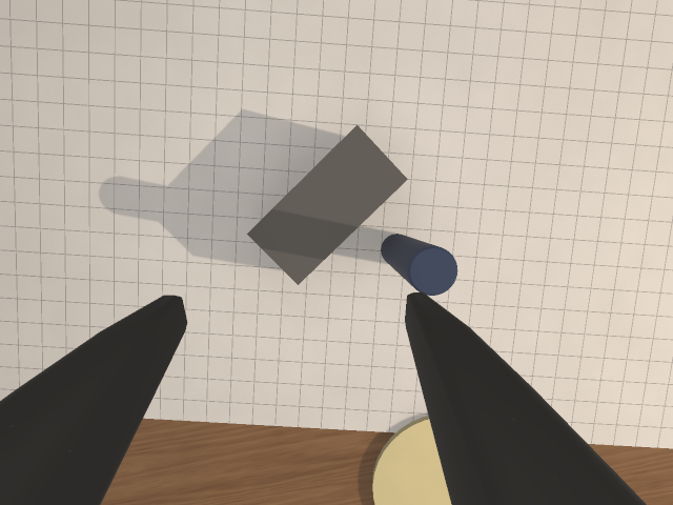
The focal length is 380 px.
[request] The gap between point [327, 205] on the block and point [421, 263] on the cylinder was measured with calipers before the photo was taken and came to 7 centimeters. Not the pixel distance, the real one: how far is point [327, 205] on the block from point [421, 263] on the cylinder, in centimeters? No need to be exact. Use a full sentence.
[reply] The vector from point [327, 205] on the block to point [421, 263] on the cylinder has a length of 7 centimeters.
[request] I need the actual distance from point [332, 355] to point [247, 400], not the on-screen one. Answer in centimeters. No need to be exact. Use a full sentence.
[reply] The segment joining point [332, 355] and point [247, 400] has a length of 7 centimeters.
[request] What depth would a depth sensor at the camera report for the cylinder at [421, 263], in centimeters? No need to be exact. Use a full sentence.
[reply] The distance from the camera to the cylinder at [421, 263] is 16 centimeters.
